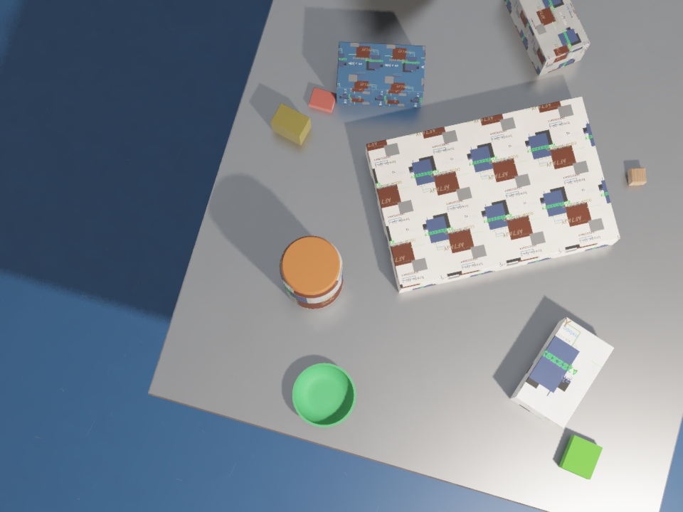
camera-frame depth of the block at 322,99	1.73m
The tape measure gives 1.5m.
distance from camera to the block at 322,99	1.5m
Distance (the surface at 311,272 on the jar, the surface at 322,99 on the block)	0.27m
